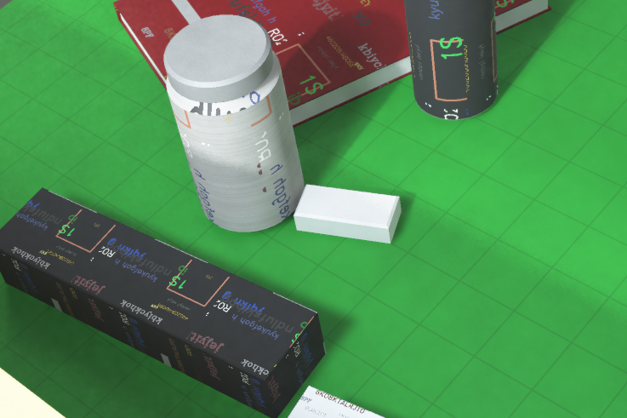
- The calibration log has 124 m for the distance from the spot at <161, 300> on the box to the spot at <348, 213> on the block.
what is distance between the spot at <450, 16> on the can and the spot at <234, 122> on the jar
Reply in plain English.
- ~144 mm
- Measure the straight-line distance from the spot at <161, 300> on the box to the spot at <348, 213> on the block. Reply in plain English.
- I think there's been a mix-up: it looks like 124 mm, not 124 m.
